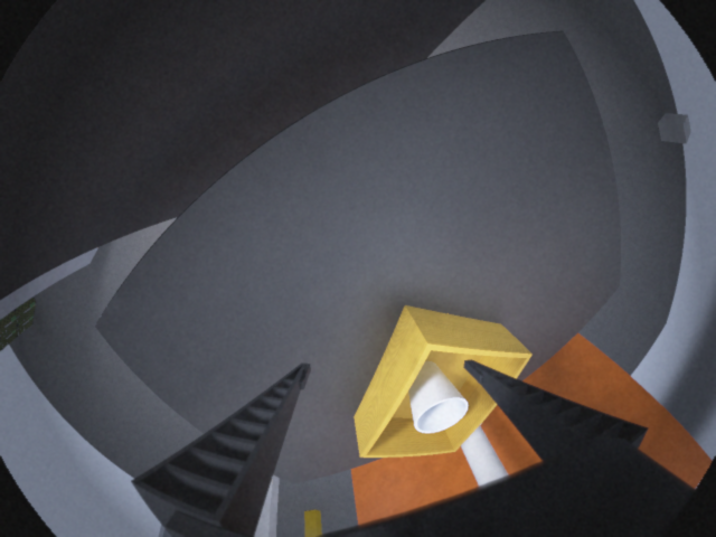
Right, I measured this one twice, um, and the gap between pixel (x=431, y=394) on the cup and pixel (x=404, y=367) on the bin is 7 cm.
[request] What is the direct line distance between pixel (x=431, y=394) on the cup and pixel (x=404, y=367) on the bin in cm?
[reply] 7 cm
